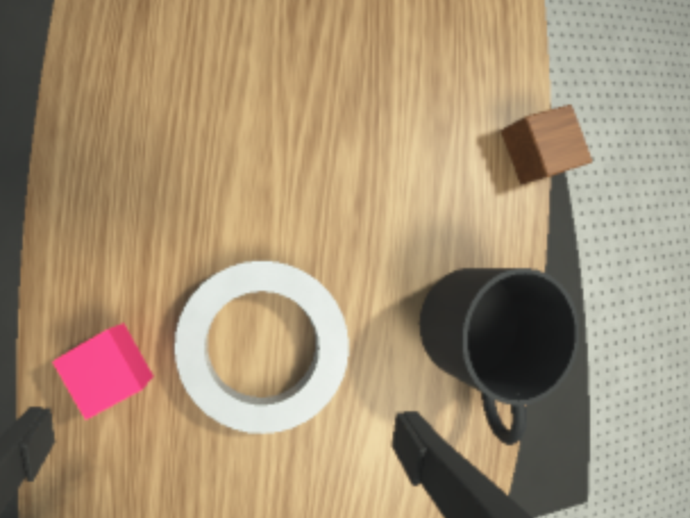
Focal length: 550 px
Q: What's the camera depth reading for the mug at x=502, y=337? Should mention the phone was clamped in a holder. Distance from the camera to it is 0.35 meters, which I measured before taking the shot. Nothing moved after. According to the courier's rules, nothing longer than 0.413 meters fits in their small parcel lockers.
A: 0.35 meters
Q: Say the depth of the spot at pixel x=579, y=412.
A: 0.364 meters
